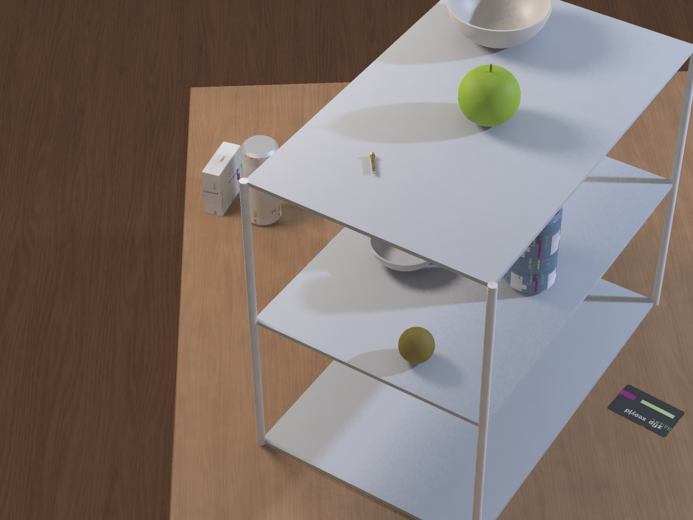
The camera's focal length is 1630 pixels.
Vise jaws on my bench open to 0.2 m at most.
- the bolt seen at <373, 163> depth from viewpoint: 1.82 m
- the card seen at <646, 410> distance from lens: 2.13 m
